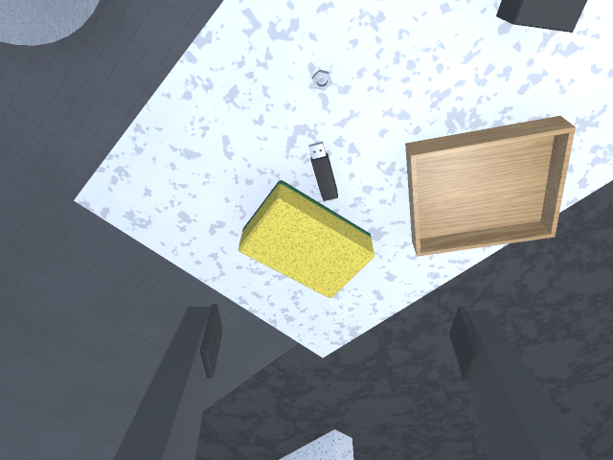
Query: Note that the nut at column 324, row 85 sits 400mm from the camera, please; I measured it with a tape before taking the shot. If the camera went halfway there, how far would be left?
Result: 200mm
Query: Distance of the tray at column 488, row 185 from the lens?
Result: 466mm
